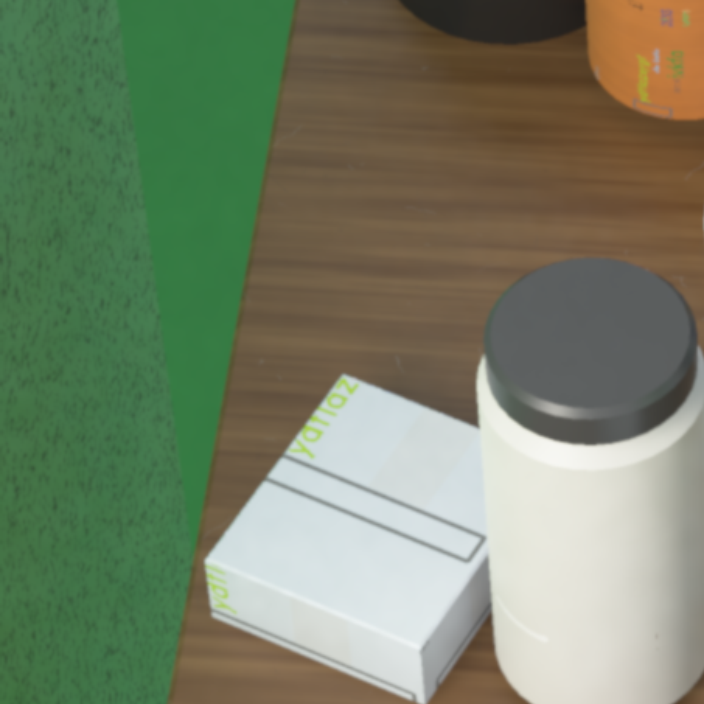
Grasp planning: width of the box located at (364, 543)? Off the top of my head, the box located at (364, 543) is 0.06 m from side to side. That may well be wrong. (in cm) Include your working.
Distance ≈ 162.2 cm
Edge pixels: (260, 486), (491, 583)
Size in pixels = √((491 - 260)² + (583 - 486)²) = 251 px
Focal length ≈ 5660 px
Actual size = distance × size in pixels / focal length = 162.2 × 251 / 5660 = 7.2 cm
